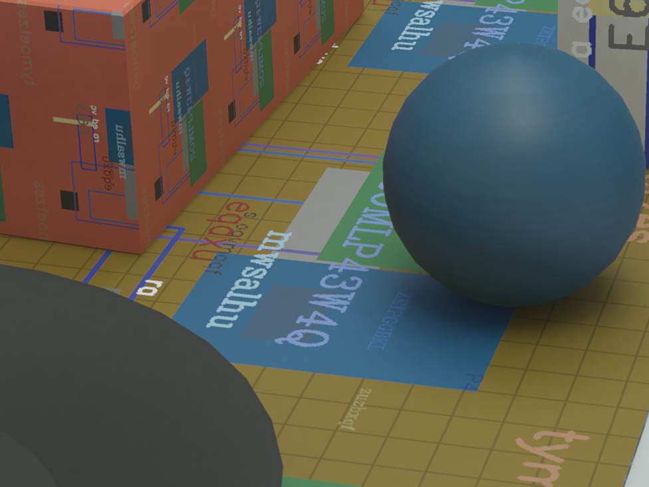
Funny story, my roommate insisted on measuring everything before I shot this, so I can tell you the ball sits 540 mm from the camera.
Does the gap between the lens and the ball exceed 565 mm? nope
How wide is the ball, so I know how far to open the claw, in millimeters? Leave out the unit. 57
